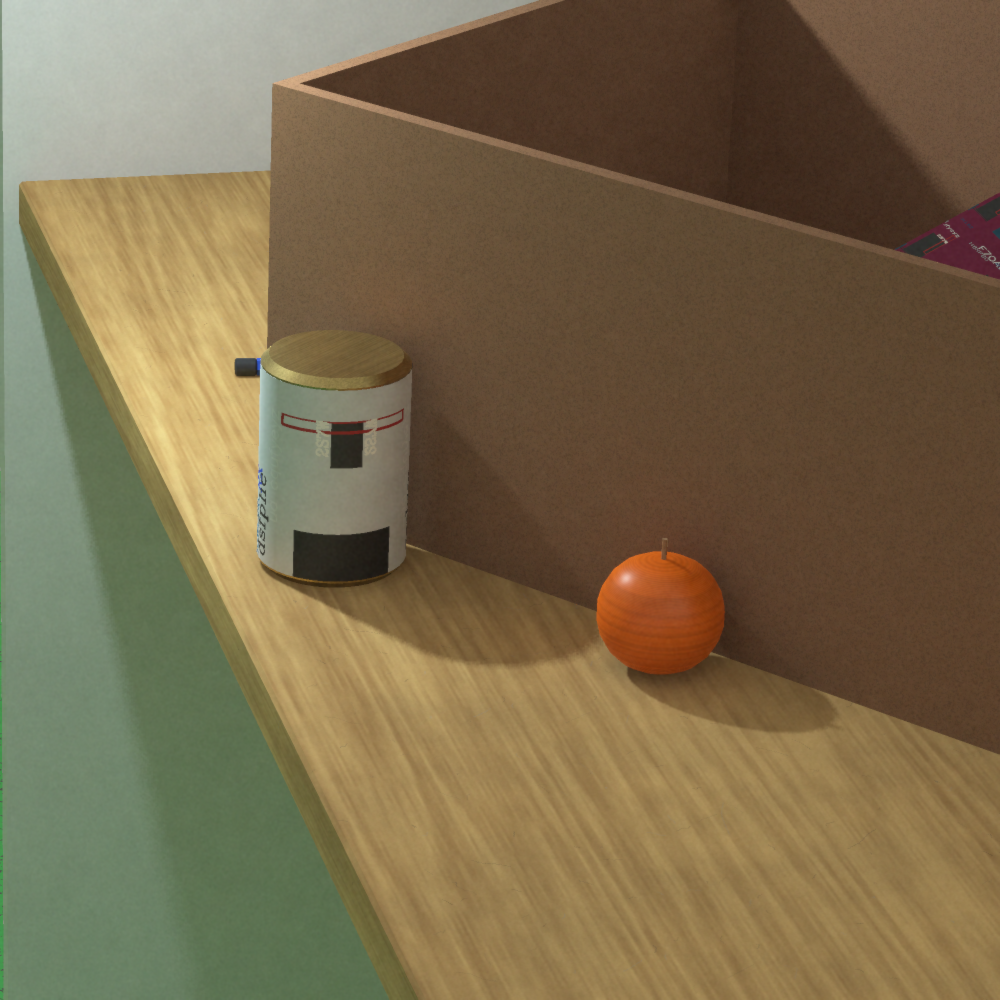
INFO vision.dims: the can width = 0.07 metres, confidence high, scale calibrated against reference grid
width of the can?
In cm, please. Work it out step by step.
Physical size ≈ 7.0 cm (given)
Answer: 7.0 cm
